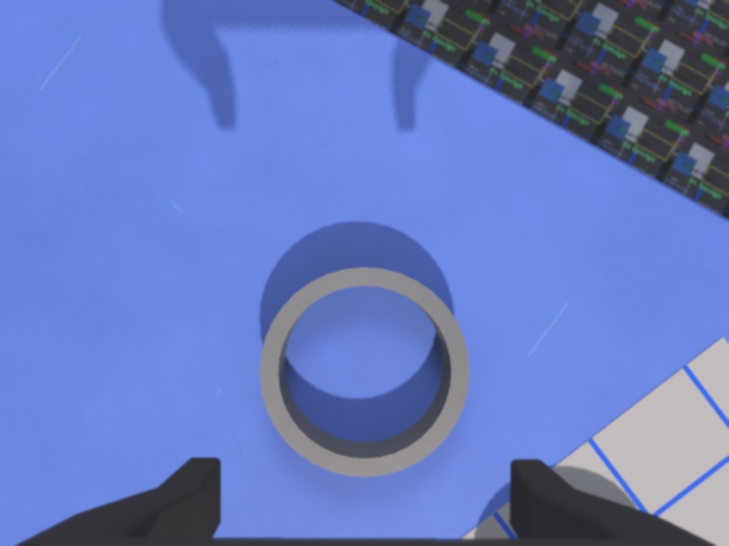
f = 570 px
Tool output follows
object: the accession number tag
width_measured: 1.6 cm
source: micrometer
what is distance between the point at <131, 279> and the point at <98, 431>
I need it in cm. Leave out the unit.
7.5
